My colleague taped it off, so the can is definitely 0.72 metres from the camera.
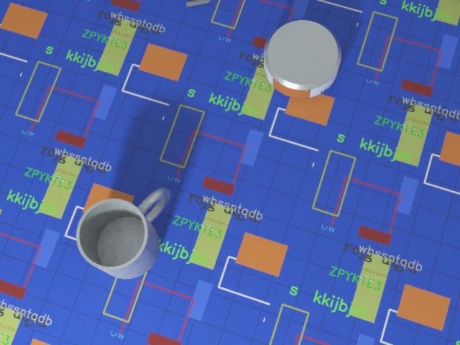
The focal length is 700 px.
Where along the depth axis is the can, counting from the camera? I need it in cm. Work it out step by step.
Distance from the camera ≈ 72.0 cm, as given
Answer: 72.0 cm
